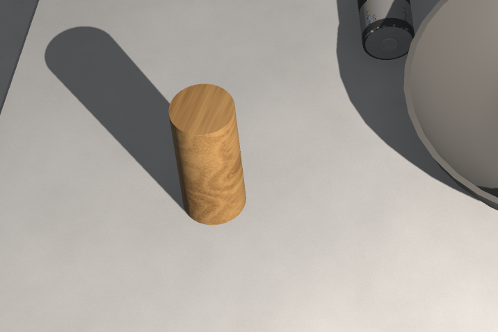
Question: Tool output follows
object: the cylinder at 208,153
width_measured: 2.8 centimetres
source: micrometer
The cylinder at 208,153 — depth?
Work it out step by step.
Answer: Actual span = 2.8 cm (given)
Edges: (176, 158), (240, 150)
Span in pixels = sqrt((240 - 176)**2 + (158 - 150)**2) = 64 px
Focal length ~ 2160 px
Distance = focal length * actual span / span in pixels = 2160 * 2.8 / 64 = 94.5 cm
